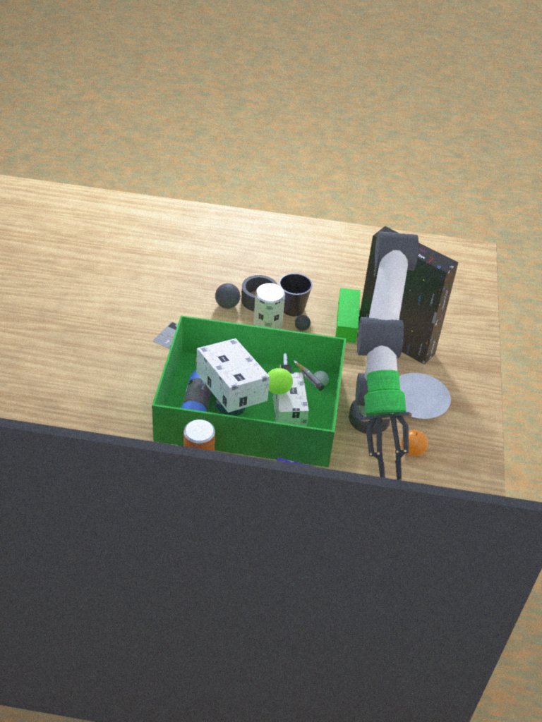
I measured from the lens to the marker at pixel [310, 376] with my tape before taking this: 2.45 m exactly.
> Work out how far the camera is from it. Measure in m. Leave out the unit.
2.45
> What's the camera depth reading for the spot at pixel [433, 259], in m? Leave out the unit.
2.46
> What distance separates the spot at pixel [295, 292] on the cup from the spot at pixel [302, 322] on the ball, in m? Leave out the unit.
0.14
